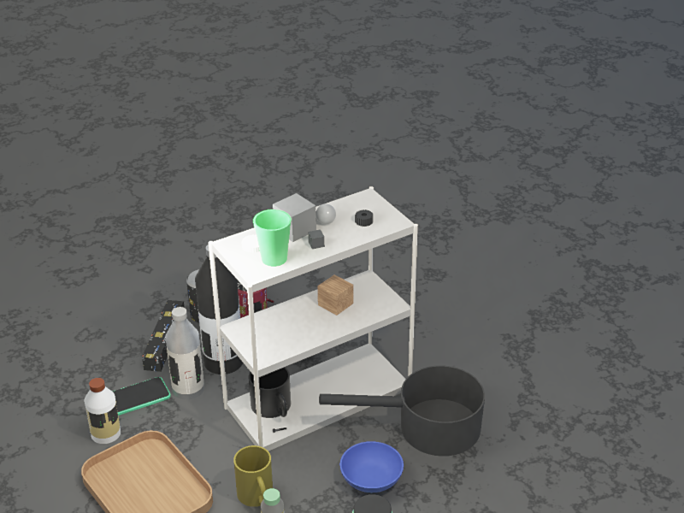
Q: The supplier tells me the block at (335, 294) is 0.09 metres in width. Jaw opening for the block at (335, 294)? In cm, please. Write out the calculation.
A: Physical size ≈ 9.0 cm (from the question)
So the width is 9.0 cm.
